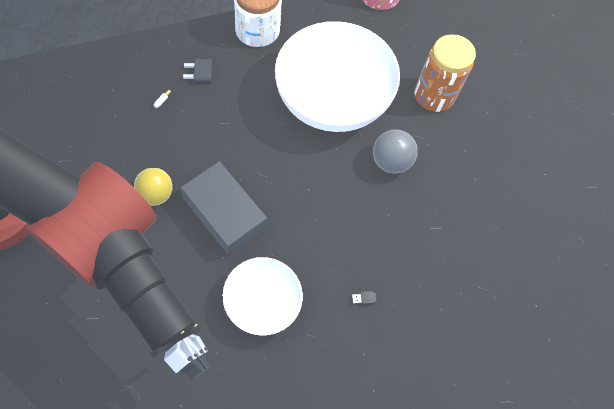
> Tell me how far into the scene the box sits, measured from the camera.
around 94.4 cm
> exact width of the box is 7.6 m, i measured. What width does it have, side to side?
It looks closer to 7.6 cm, so I'd double-check that 7.6 m.
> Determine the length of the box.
around 12.3 cm
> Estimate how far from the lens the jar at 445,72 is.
around 96.4 cm
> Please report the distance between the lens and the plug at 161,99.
around 105.6 cm
